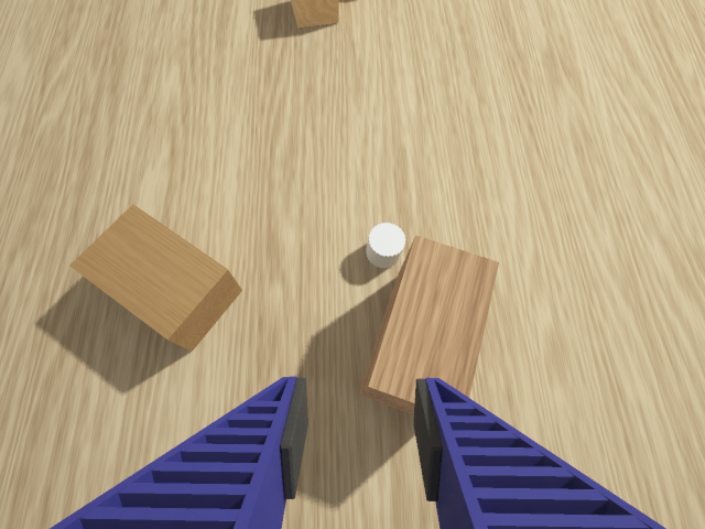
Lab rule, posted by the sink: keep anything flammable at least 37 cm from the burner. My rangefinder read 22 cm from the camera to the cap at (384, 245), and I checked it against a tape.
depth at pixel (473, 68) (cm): 29.7
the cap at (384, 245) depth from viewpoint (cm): 22
